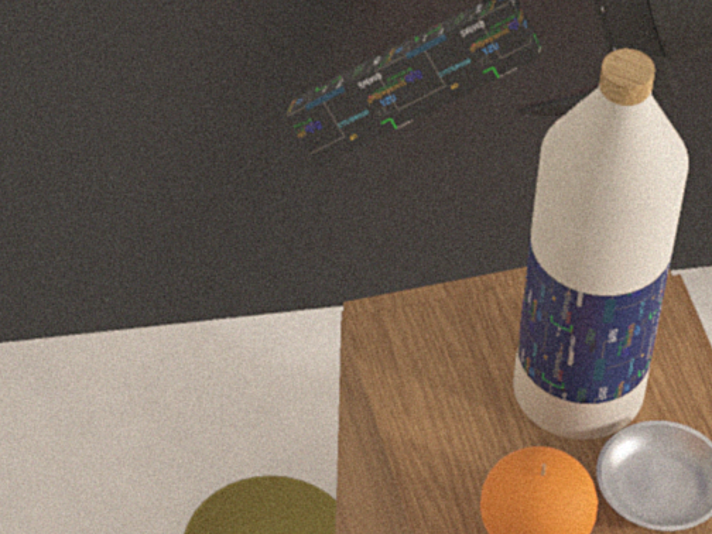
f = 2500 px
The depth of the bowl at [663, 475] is 1.64 metres.
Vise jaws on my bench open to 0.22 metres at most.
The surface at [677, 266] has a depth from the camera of 3.29 metres.
